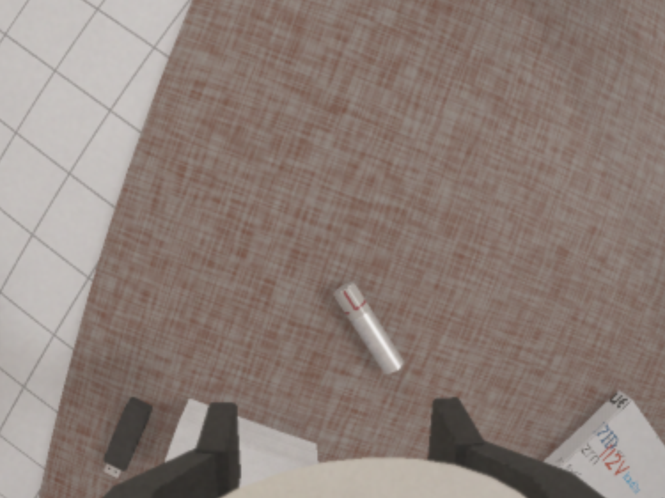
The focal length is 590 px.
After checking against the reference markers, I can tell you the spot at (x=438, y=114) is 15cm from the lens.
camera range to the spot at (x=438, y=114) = 15cm
